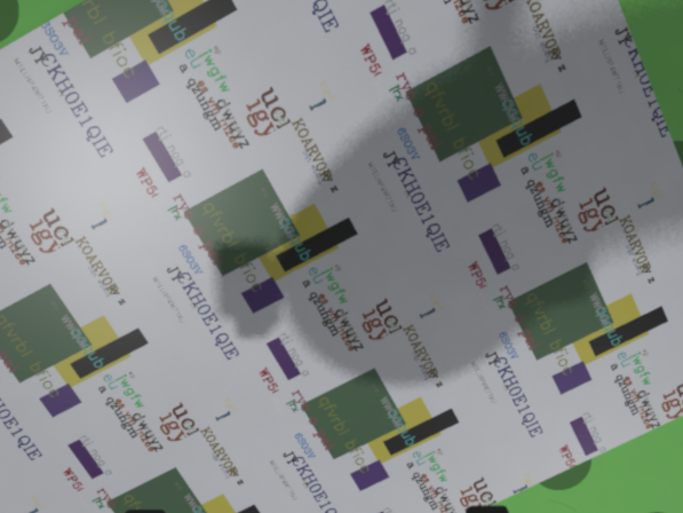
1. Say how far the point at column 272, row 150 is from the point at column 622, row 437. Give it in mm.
156
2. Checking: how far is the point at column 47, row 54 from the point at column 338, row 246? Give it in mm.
103
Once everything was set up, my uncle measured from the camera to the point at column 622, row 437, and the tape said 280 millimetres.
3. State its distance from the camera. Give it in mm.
280
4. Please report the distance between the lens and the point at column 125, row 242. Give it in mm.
243
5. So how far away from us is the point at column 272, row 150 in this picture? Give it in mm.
238
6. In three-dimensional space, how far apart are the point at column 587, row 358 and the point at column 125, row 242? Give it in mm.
154
